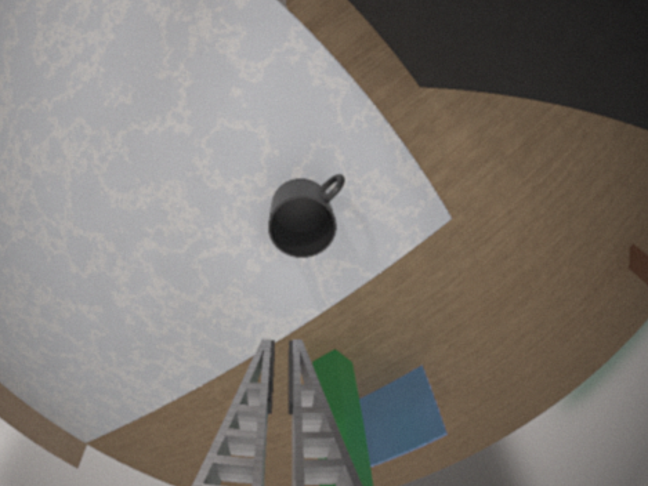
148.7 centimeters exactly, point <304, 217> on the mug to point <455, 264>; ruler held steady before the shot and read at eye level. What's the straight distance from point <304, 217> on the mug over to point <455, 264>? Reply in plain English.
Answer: I get 148.7 centimeters.
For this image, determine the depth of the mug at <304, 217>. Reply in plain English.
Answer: 49.7 centimeters.
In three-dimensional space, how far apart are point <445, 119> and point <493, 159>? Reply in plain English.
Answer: Straight line: 37.2 centimeters.
